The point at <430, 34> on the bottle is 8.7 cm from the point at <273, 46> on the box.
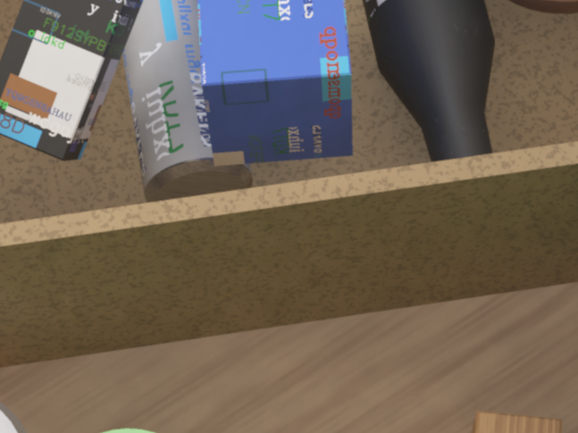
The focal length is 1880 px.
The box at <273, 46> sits 61.1 cm from the camera.
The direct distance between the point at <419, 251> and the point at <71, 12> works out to 14.2 cm.
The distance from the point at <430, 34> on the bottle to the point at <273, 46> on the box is 8.7 cm.
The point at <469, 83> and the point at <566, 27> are 7.4 cm apart.
